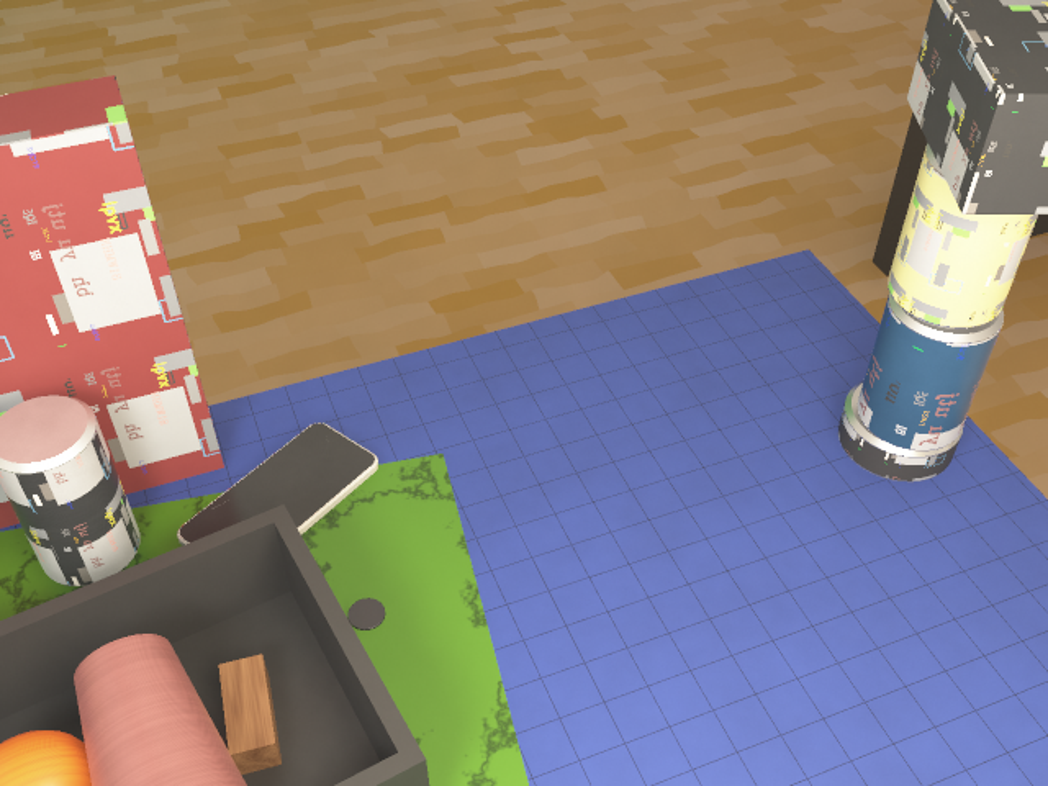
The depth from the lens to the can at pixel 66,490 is 68.7 cm.
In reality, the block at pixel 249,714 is 2.7 cm wide.
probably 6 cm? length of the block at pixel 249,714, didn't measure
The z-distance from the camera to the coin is 73.4 cm.
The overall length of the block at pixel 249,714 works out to 6.6 cm.
